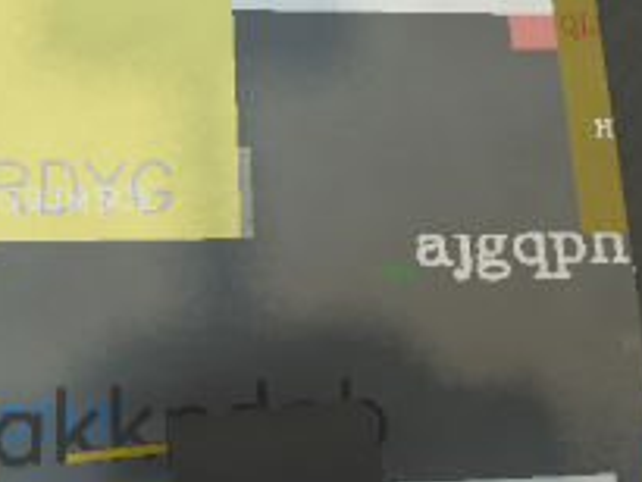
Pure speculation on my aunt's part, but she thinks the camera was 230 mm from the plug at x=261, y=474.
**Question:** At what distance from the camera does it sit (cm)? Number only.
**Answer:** 14.2

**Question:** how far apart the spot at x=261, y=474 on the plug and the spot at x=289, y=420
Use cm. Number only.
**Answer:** 1.1

